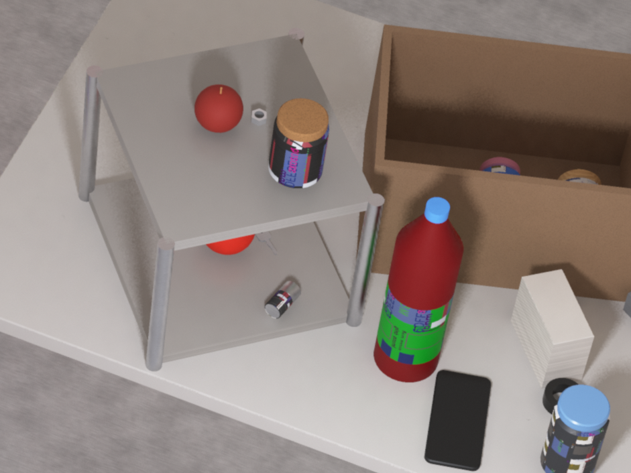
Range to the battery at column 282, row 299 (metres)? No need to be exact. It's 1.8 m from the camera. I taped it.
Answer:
1.8
